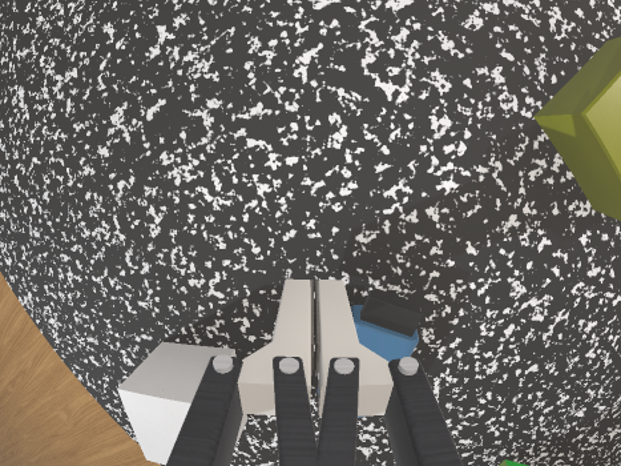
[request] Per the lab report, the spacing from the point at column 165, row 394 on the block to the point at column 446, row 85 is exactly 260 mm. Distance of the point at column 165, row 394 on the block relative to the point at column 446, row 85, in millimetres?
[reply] You said it's 260 mm.
